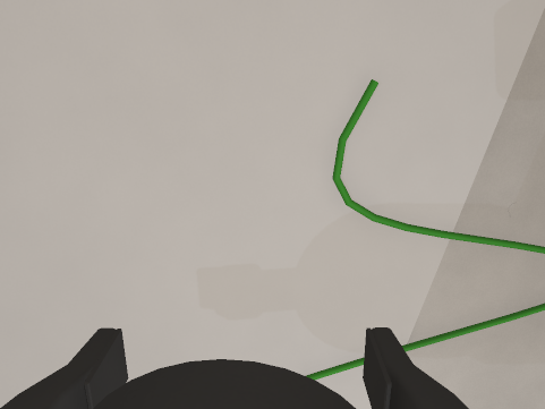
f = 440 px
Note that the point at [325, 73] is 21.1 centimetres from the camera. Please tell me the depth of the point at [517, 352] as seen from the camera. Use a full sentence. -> The camera is separated from the point at [517, 352] by 28.7 centimetres.
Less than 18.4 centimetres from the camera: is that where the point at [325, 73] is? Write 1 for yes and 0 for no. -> 0
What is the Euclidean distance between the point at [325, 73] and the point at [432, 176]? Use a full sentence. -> As the crow flies, the point at [325, 73] to the point at [432, 176] is 8 centimetres.
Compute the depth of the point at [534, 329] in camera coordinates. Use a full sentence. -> The point at [534, 329] is at a depth of 28.3 centimetres.
